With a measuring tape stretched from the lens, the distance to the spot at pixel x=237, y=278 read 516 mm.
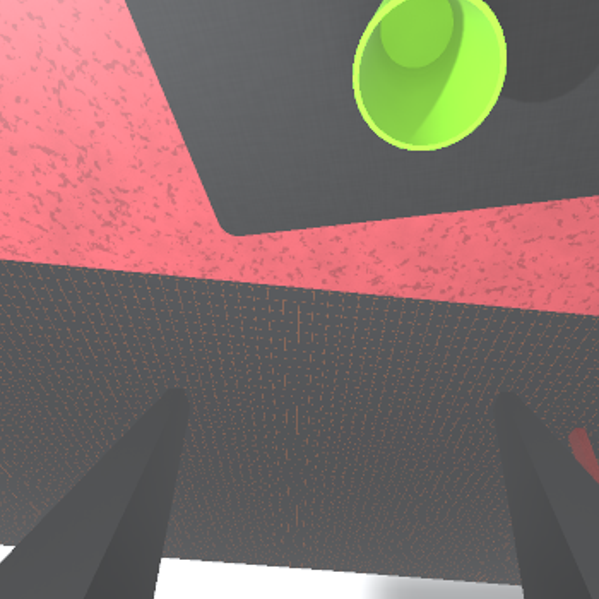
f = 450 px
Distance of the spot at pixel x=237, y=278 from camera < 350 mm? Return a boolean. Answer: False
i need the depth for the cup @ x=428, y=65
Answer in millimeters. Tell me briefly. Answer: The camera is 337 mm from the cup @ x=428, y=65.
